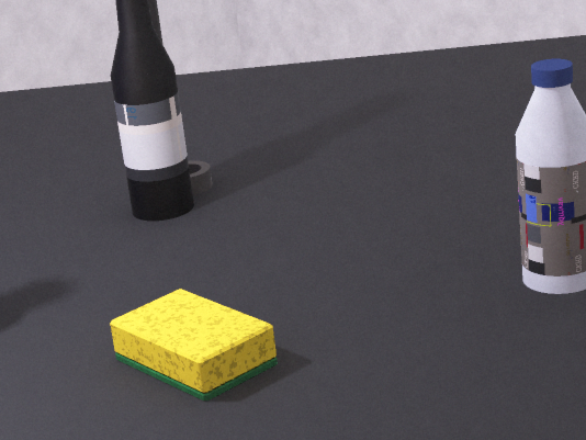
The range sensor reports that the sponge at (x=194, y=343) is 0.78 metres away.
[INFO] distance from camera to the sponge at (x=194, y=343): 0.78 metres
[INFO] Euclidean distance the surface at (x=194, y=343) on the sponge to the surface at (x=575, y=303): 0.218 metres
